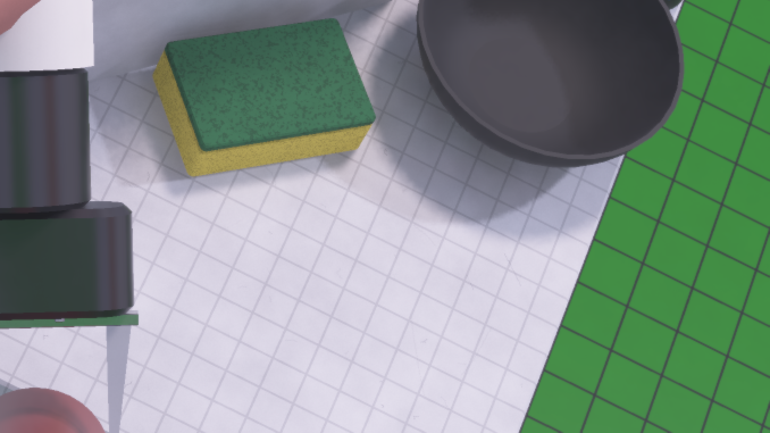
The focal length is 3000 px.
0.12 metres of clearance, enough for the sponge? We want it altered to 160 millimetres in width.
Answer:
yes
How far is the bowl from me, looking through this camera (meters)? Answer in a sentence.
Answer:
That's 1.85 metres.
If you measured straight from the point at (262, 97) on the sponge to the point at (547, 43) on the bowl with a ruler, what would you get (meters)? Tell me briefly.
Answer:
Roughly 0.21 metres.
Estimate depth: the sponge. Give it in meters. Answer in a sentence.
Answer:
I'd estimate 1.73 metres.
